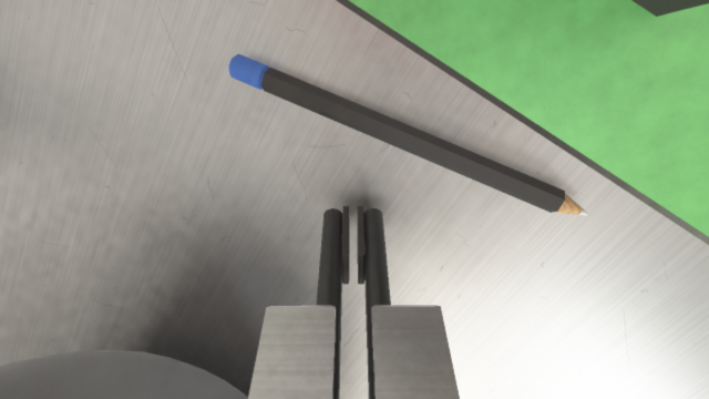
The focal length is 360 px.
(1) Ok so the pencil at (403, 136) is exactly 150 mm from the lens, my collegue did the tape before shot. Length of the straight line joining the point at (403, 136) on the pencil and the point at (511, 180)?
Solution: 47 mm
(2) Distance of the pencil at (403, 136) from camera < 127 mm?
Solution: No
